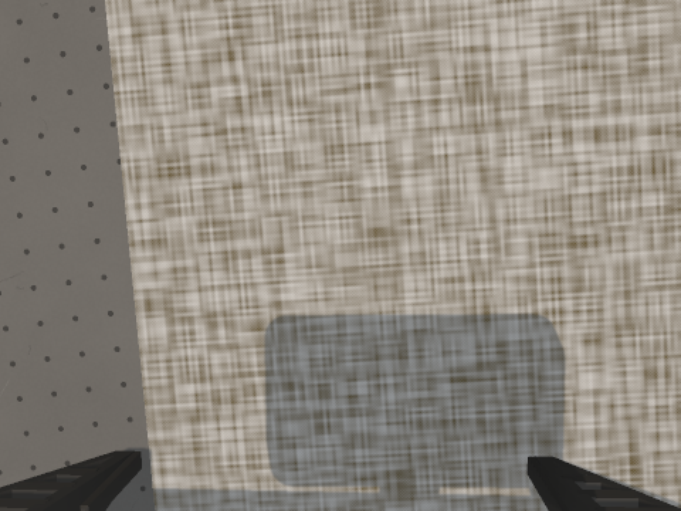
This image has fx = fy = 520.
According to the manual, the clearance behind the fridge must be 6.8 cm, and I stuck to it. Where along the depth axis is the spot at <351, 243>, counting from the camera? 13.7 cm
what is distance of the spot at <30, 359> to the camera 14.9 cm
